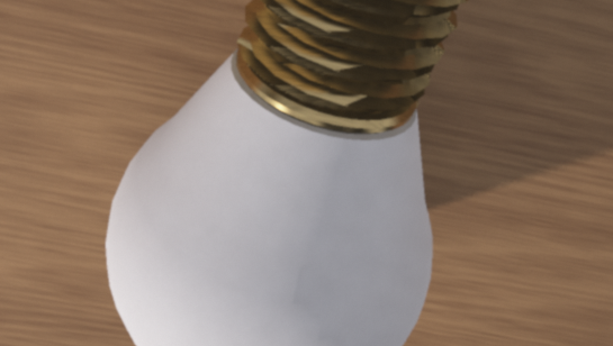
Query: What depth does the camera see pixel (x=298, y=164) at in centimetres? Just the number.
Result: 7.8
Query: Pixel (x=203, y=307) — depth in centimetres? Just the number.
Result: 8.1
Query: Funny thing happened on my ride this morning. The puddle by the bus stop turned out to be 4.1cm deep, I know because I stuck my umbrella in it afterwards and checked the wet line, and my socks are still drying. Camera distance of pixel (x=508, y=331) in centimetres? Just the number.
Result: 16.1
